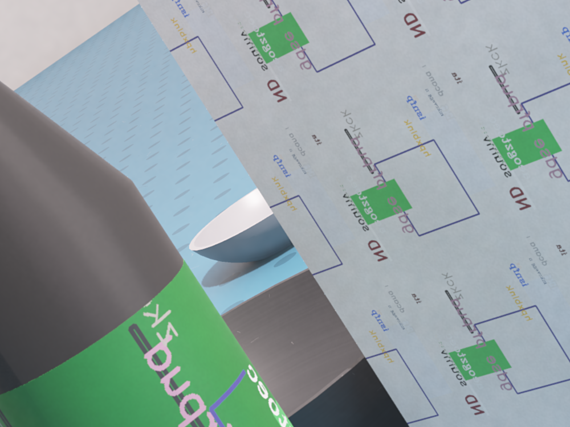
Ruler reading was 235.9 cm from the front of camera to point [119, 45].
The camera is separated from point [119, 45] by 235.9 cm.
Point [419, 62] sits 34.9 cm from the camera.
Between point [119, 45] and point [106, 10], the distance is 63.4 cm.
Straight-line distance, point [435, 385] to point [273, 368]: 12.4 cm.
